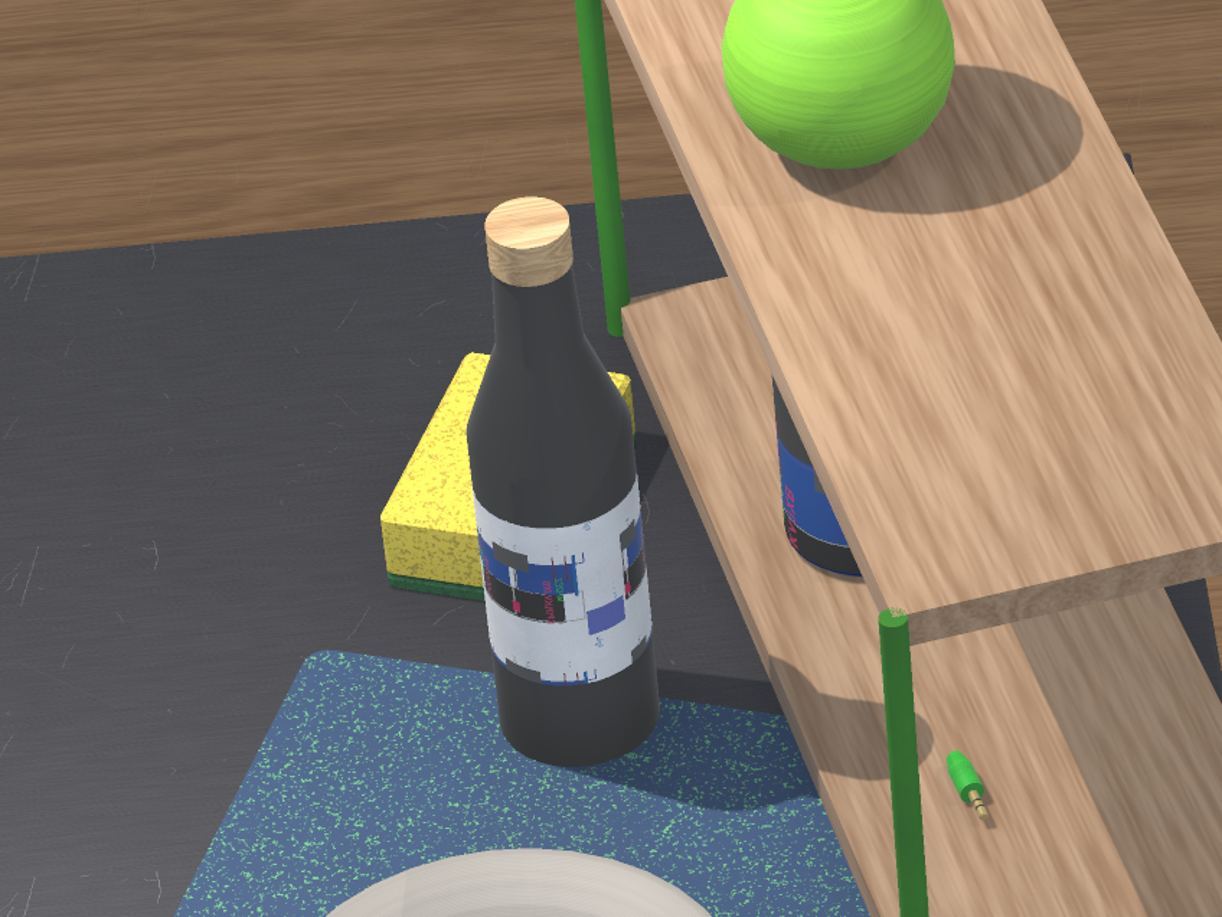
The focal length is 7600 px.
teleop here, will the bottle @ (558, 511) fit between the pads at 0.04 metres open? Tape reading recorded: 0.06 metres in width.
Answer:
no
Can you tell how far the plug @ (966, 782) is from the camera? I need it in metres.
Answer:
2.82 metres from the camera.
